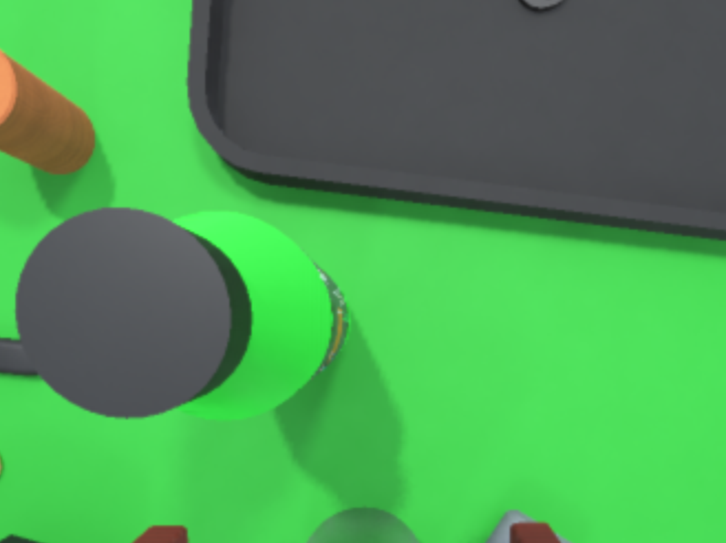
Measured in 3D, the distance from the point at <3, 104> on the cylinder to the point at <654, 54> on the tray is 245mm.
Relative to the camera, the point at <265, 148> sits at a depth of 233mm.
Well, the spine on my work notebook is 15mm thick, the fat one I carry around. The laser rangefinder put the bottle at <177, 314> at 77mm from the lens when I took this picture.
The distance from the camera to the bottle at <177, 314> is 77mm.
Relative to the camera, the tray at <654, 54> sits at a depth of 233mm.
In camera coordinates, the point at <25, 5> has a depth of 247mm.
